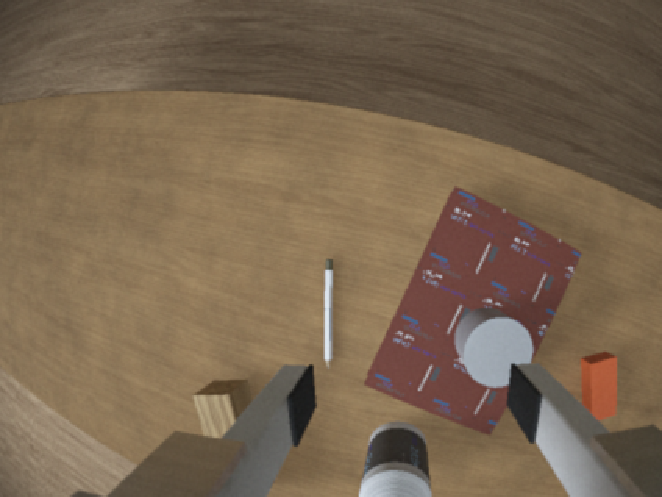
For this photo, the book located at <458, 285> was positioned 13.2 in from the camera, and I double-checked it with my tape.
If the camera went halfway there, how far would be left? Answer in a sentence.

That would be 6.6 in.

